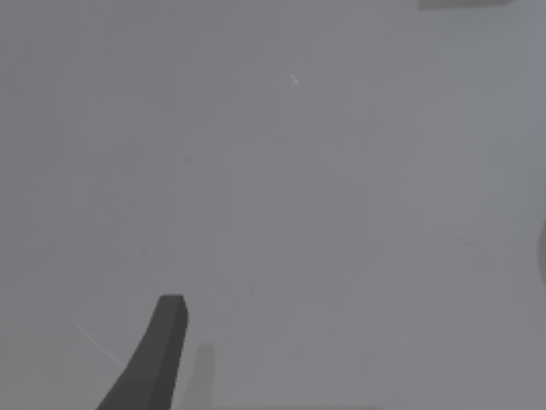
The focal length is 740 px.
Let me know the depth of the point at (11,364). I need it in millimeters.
About 278 millimeters from the camera.
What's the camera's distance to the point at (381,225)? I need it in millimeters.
It's 231 millimeters away.
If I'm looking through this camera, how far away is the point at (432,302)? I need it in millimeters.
I'd estimate 225 millimeters.
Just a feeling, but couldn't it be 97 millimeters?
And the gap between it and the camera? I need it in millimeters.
The camera is 225 millimeters from the point at (432,302).
